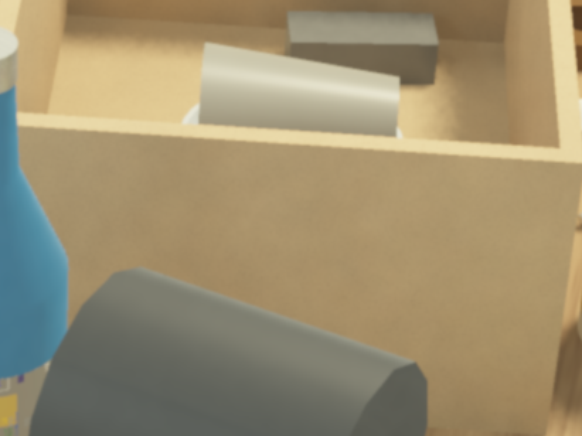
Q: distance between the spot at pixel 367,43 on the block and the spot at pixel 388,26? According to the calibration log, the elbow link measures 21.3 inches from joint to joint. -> 1 inch
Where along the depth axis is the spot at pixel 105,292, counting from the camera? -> 33.4 inches
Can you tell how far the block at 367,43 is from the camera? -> 68.3 inches
